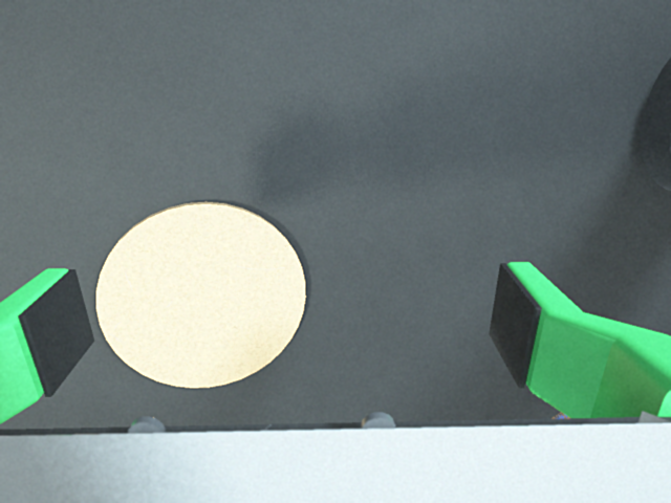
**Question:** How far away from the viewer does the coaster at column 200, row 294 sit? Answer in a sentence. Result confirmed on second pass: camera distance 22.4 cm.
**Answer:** The range from the camera to the coaster at column 200, row 294 is 22.4 cm.

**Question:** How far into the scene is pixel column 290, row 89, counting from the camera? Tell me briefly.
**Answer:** The depth of pixel column 290, row 89 is 20.9 cm.

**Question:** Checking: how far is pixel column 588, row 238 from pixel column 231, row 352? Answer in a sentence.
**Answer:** The vector from pixel column 588, row 238 to pixel column 231, row 352 has a length of 22.8 cm.

